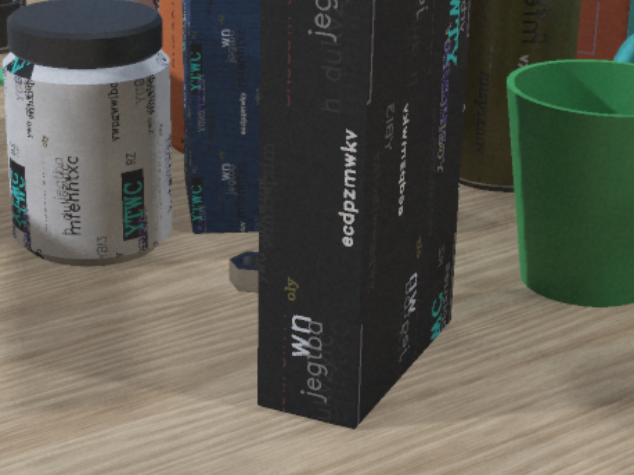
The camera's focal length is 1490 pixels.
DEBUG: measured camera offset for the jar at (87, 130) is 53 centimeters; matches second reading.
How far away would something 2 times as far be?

106 centimeters

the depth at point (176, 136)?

66.5 centimeters

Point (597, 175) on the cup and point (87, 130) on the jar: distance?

17.9 centimeters

